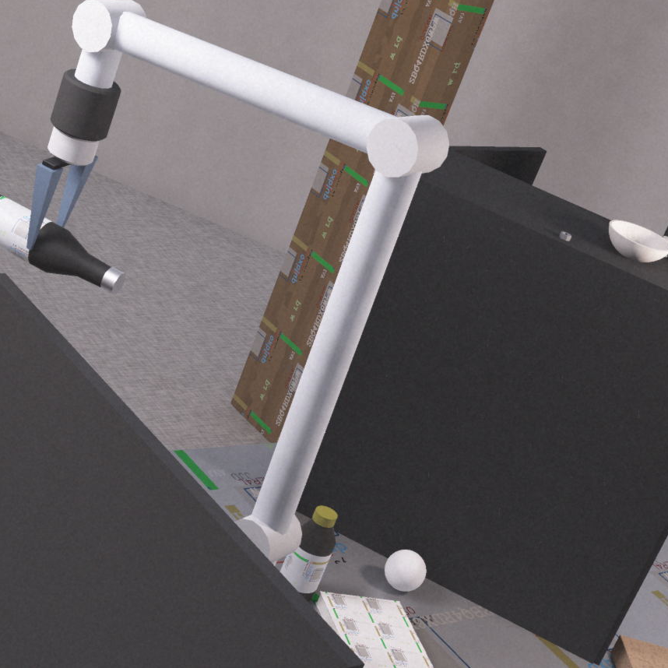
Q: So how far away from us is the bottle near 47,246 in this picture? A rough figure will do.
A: About 193 centimeters.
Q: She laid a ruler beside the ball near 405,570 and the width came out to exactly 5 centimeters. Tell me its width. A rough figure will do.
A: 5 centimeters.
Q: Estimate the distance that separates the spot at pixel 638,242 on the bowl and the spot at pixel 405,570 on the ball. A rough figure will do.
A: About 49 centimeters.
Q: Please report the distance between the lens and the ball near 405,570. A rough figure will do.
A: About 193 centimeters.
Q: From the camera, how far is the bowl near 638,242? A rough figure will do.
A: About 189 centimeters.
